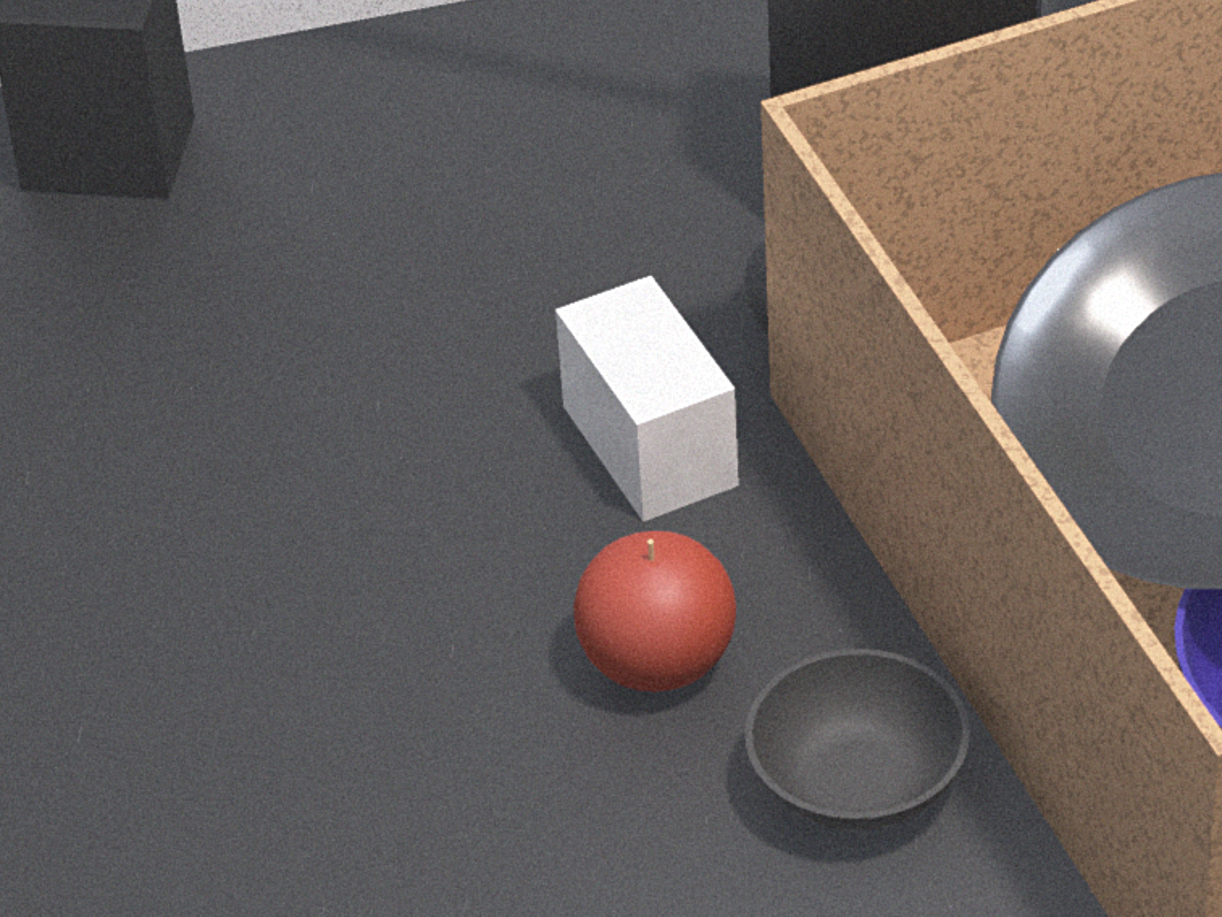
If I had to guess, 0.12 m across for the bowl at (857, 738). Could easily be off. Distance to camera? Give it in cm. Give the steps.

True size ≈ 8.6 cm
Edges: (764, 785), (953, 690)
Size in pixels = √((953 - 764)² + (785 - 690)²) = 212 px
Focal length ≈ 4090 px
Depth = focal length × true size / size in pixels = 4090 × 8.6 / 212 = 165.9 cm
